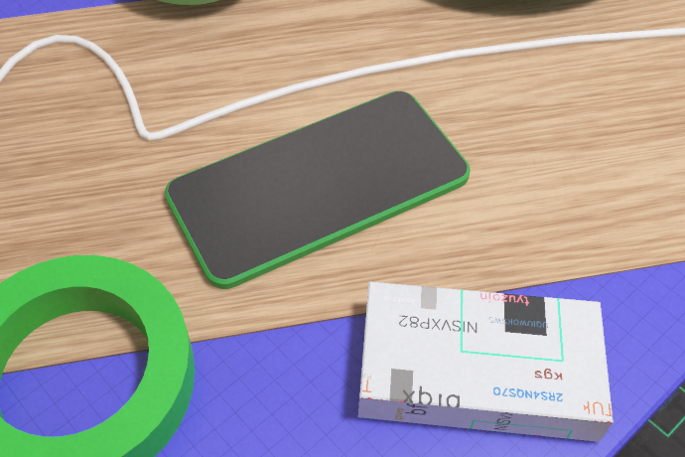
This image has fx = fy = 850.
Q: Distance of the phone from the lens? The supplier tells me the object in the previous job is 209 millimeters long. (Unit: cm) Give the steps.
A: Real span ≈ 16.0 cm
Edges: (187, 240), (440, 128)
Apparent span = √((440 - 187)² + (240 - 128)²) = 277 px
Distance = focal length · real span / apparent span = 850 · 16.0 / 277 = 49.1 cm
